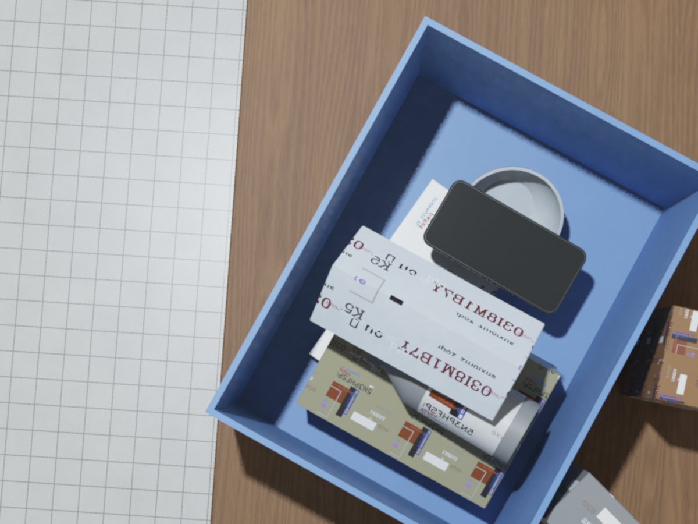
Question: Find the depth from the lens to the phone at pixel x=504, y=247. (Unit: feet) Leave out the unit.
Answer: 4.6

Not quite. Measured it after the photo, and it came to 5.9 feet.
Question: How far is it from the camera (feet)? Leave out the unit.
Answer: 5.9

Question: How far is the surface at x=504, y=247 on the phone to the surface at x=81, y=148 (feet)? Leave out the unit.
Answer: 4.6

